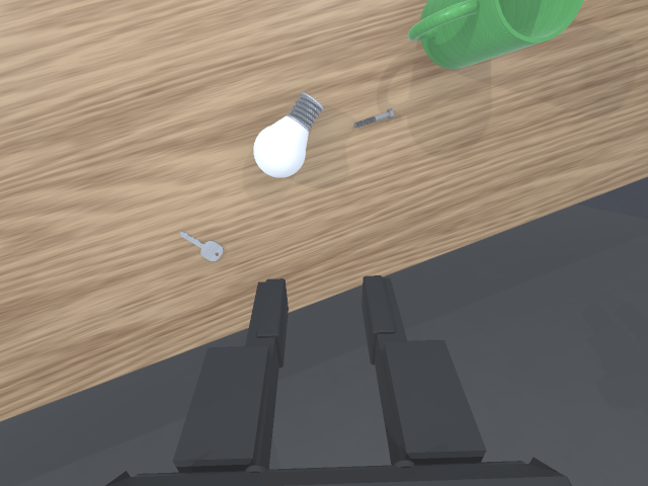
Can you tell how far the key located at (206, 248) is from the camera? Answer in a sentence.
Measured from the camera, the key located at (206, 248) is 374mm away.

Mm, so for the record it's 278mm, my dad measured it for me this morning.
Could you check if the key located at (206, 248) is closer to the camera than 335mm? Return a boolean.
True

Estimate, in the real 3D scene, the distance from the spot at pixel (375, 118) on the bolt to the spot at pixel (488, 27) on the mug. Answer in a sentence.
The direct distance between the spot at pixel (375, 118) on the bolt and the spot at pixel (488, 27) on the mug works out to 93mm.

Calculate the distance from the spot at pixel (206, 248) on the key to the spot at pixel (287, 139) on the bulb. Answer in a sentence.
In the real scene, the spot at pixel (206, 248) on the key and the spot at pixel (287, 139) on the bulb are separated by 108mm, point to point.

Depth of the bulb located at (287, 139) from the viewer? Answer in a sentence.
In camera coordinates, the bulb located at (287, 139) has a depth of 237mm.

